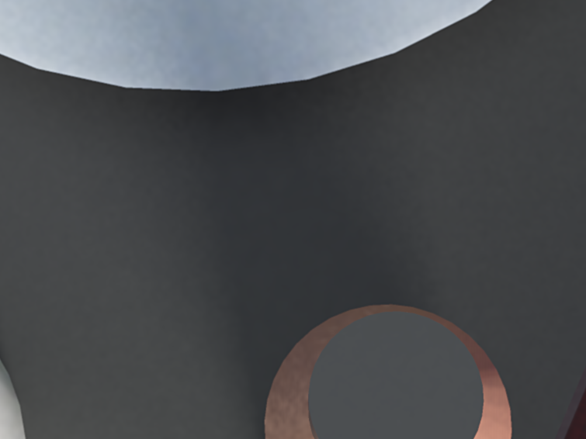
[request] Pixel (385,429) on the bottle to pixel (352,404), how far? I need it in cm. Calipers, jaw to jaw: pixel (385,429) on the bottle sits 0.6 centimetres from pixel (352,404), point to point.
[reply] Straight line: 0.6 centimetres.
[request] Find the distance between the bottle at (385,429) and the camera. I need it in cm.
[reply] Depth: 35.2 centimetres.
